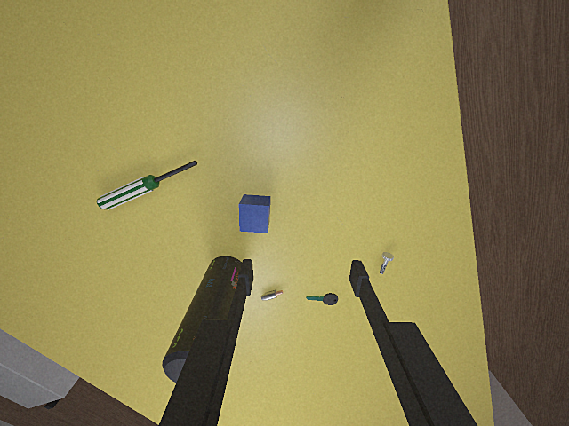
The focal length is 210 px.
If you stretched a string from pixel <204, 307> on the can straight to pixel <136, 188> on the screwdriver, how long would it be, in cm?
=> 14.8 cm
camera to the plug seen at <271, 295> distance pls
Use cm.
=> 31.5 cm
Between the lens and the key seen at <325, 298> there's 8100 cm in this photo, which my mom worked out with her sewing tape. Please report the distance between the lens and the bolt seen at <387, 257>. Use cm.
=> 27.8 cm
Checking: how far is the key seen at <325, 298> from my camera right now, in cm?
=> About 32.7 cm, going by the photo. Is 8100 cm a typo?
